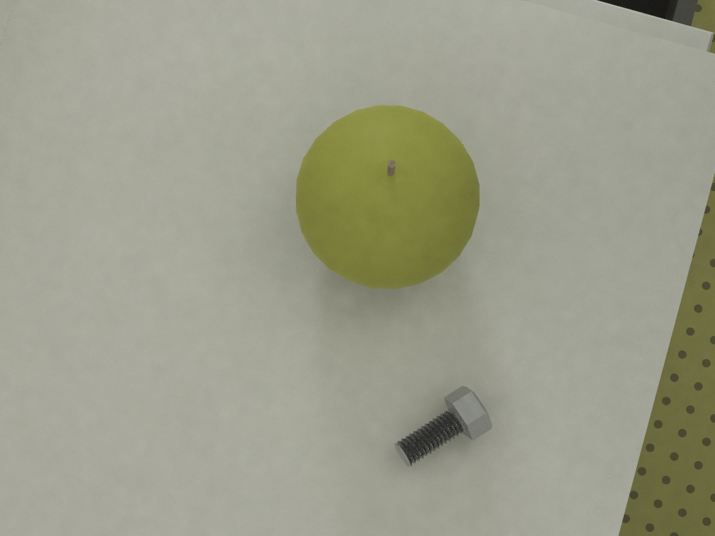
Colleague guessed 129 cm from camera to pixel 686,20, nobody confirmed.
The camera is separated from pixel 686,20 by 121 cm.
